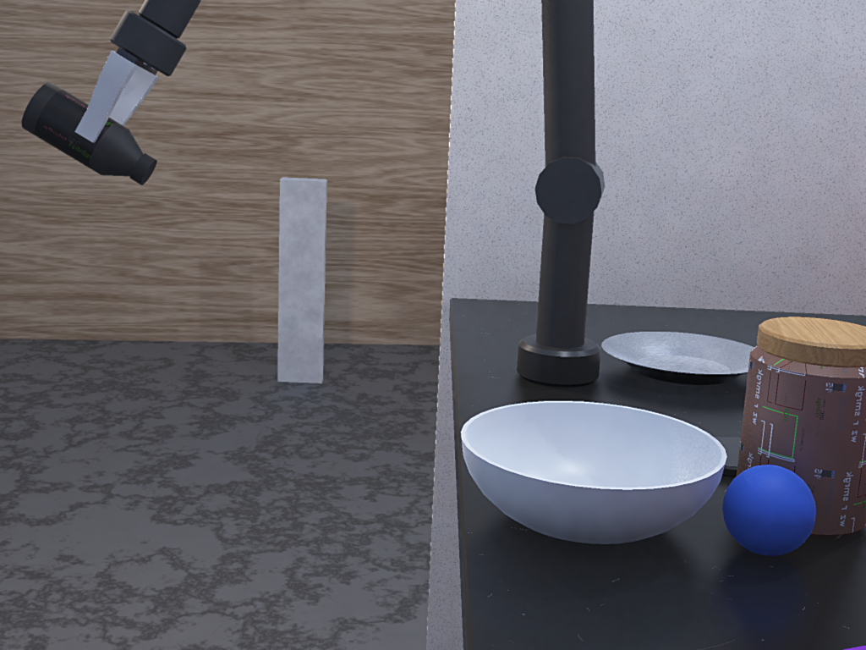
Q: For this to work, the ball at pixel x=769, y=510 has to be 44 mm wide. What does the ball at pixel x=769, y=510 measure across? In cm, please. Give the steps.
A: Distance: about 69.4 cm
Endpoints: (722, 510), (815, 510)
Apparent size = 815 - 722 = 93 px
Focal length: about 1120 px
Physical size = distance * apparent size / focal length = 69.4 * 93 / 1120 = 5.8 cm
